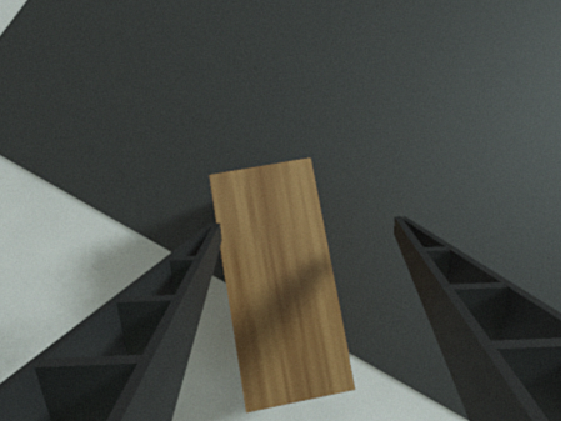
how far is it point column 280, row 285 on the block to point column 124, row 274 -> Around 3.7 in.
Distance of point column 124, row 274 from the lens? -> It's 8.8 in away.
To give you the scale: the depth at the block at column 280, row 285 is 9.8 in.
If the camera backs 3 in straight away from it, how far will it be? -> Going by the figure you gave, it's 12.8 in.
